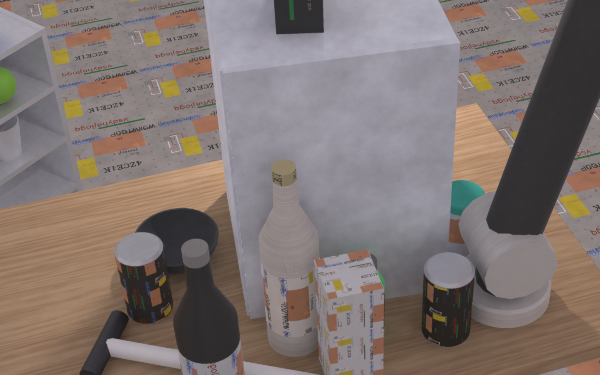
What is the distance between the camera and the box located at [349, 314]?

1.32 meters

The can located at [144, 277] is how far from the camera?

1.47 meters

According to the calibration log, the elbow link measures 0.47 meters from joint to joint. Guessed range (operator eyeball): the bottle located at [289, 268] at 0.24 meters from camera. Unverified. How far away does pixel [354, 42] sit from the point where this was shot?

1.29 meters

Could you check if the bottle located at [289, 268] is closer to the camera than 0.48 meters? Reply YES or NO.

NO

